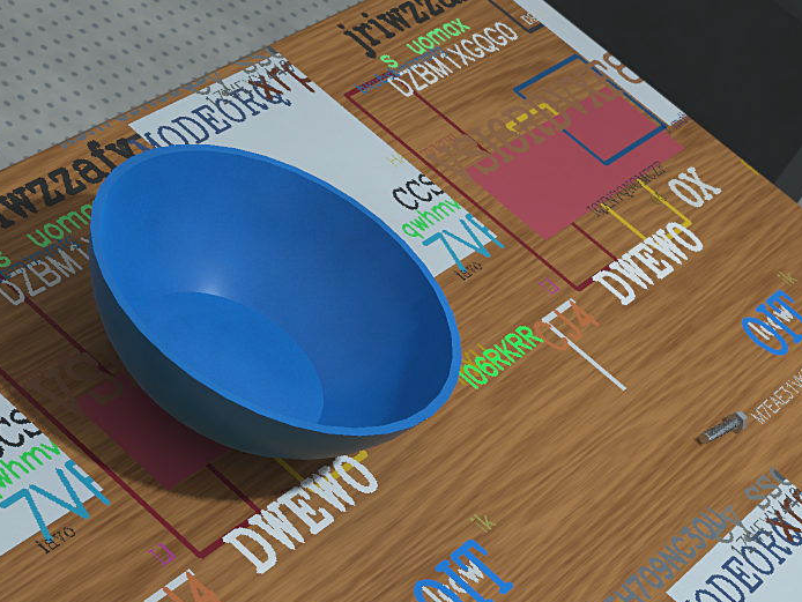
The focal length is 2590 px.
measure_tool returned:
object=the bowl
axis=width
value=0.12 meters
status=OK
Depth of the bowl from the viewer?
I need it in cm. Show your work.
Actual size ≈ 12.0 cm (given)
Edge pixels: (91, 221), (446, 399)
Apparent size = √((446 − 91)² + (399 − 221)²) = 397 px
Distance = focal length × actual size ÷ apparent size = 2590 × 12.0 ÷ 397 = 78.3 cm
